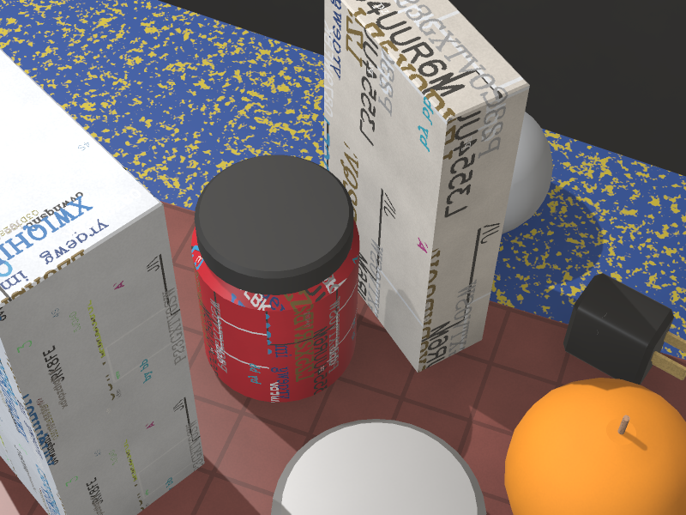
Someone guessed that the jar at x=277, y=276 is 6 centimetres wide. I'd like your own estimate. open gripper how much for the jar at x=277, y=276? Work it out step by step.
Depth ≈ 50.6 cm
Edge pixels: (195, 278), (358, 278)
Span in pixels = 358 − 195 = 163 px
Focal length ≈ 1240 px
Real span = depth × span in pixels / focal length = 50.6 × 163 / 1240 = 6.7 cm
